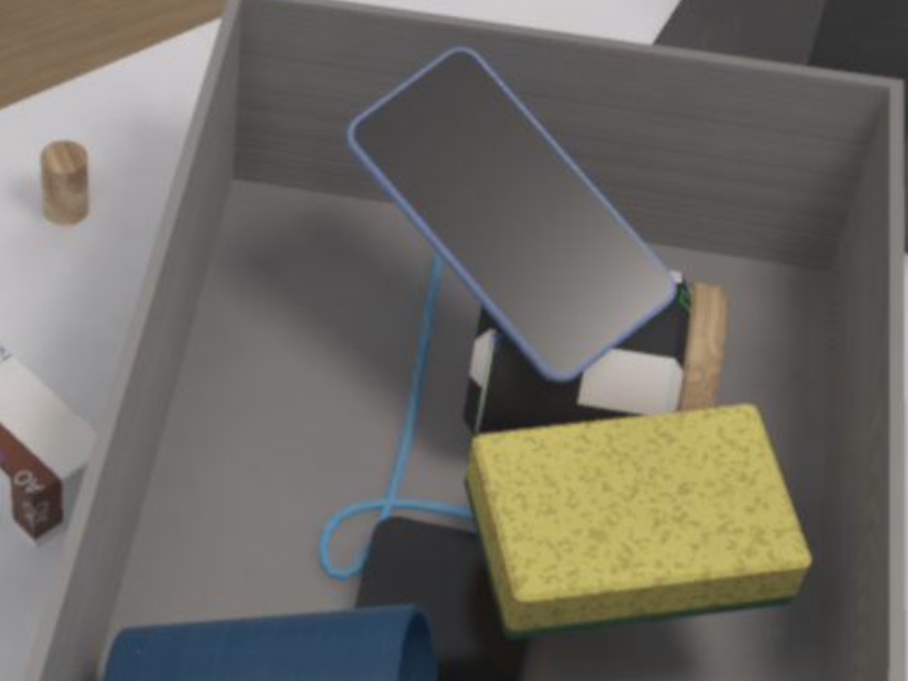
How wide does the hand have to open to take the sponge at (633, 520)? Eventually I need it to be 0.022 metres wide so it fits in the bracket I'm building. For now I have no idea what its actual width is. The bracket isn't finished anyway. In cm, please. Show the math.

Depth ≈ 87.9 cm
Endpoints: (624, 418), (649, 620)
Size in pixels = √((649 - 624)² + (620 - 418)²) = 204 px
Focal length ≈ 2300 px
Physical size = depth · size in pixels / focal length = 87.9 · 204 / 2300 = 7.8 cm
